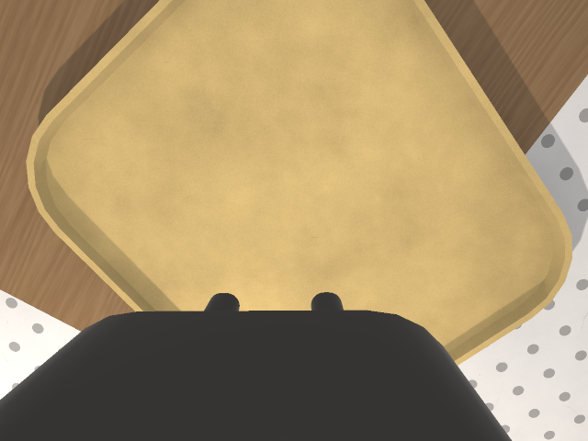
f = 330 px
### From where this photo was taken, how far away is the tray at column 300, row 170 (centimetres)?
20.5 cm

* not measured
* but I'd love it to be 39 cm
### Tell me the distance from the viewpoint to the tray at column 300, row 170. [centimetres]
20.5 cm

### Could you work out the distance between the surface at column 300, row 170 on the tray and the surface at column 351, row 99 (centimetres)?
5 cm

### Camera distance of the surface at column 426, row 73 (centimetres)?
19.1 cm

